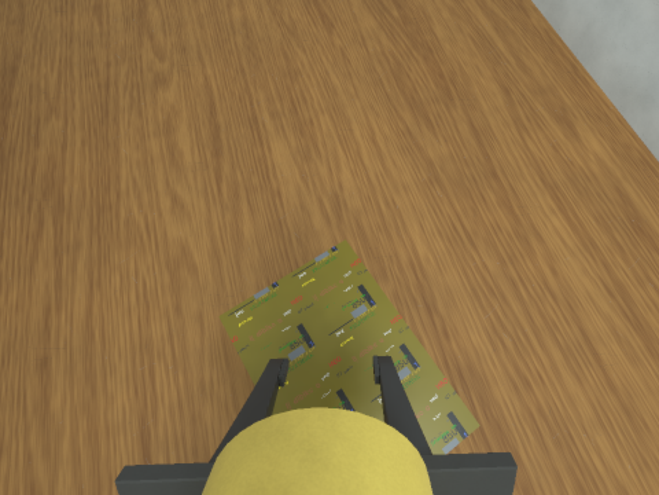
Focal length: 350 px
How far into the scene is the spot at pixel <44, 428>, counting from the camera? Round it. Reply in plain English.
Its depth is about 30 centimeters.

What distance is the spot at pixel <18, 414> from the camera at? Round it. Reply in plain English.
It's roughly 30 centimeters from the lens.

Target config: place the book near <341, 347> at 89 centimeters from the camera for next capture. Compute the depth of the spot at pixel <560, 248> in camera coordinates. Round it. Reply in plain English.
Roughly 32 centimeters from the viewpoint.

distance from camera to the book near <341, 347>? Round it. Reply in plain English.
Its depth is about 27 centimeters.

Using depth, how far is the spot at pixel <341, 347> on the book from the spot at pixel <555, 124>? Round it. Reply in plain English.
It's about 35 centimeters.

